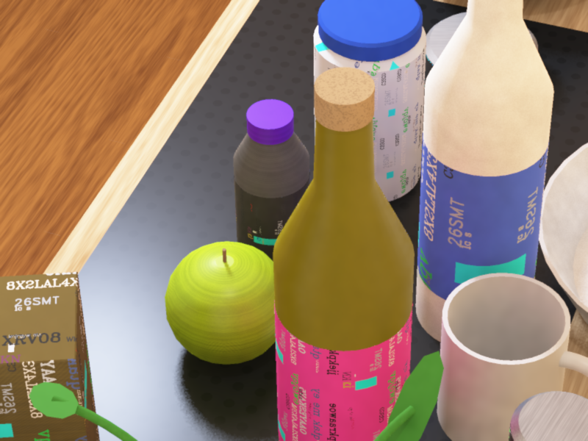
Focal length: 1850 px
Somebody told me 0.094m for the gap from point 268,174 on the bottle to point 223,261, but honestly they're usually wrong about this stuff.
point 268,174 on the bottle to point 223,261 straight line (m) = 0.07
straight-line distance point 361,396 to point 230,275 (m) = 0.163
